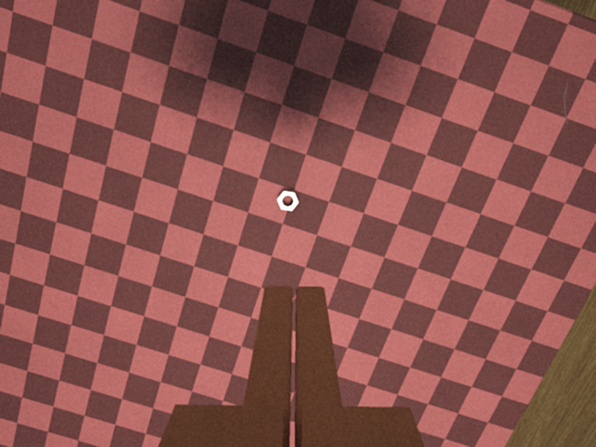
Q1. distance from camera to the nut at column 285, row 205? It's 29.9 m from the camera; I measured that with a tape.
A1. Roughly 29.9cm. The 29.9 m figure must have the wrong number or unit.

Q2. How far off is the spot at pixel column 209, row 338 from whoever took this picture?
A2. 33.3cm

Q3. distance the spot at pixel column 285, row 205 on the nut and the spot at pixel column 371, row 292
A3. 9.3cm

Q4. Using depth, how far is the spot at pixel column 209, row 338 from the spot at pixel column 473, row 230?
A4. 21.4cm

